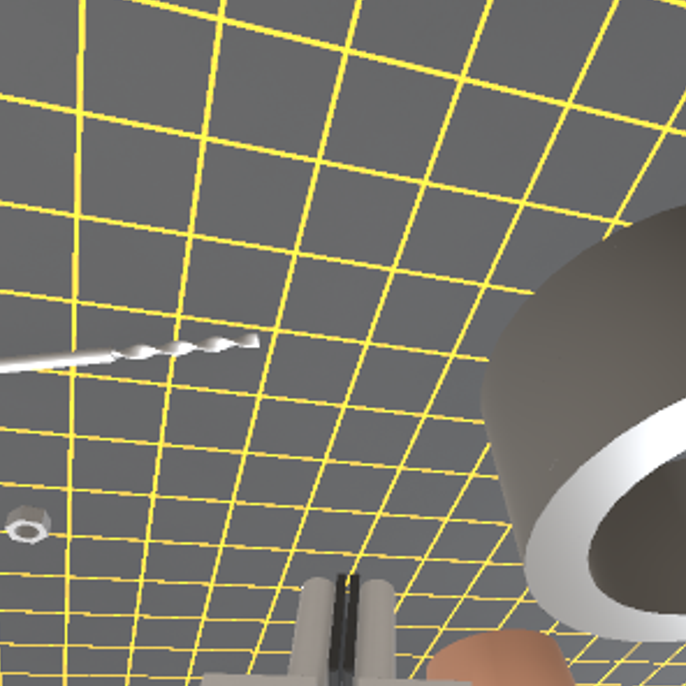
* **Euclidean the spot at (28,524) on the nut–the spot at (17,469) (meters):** 0.018
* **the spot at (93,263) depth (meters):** 0.168
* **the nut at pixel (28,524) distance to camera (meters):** 0.215
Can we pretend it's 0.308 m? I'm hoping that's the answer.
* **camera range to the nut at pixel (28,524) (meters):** 0.215
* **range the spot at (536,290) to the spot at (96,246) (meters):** 0.094
